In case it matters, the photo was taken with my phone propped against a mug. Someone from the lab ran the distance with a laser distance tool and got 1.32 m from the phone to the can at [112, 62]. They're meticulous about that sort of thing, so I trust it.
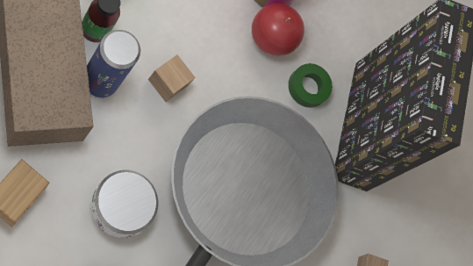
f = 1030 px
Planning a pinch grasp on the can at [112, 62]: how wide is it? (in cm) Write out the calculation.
Depth = 132.0 cm (from the question)
Edge pixels: (94, 52), (126, 74)
Span in pixels = sqrt((126 - 94)**2 + (74 - 52)**2) = 39 px
True span = depth * span in pixels / focal length = 132.0 * 39 / 1030 = 5.0 cm
